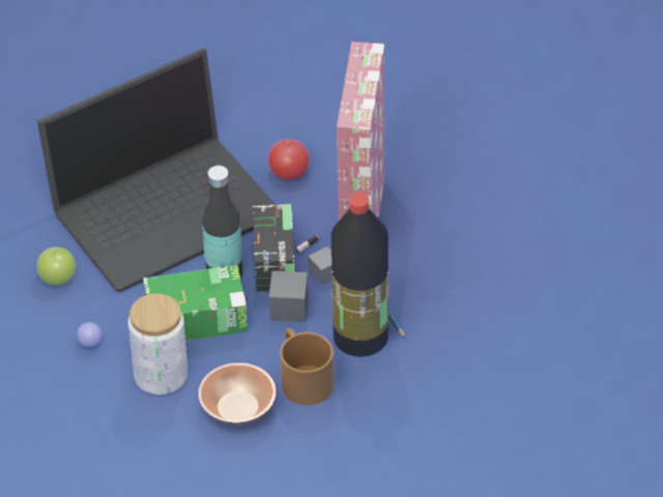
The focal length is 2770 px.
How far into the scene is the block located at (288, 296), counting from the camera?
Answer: 4.37 m.
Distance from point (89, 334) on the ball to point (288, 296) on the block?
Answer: 0.32 m.
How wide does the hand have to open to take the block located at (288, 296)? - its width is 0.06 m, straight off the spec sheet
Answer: 0.06 m.
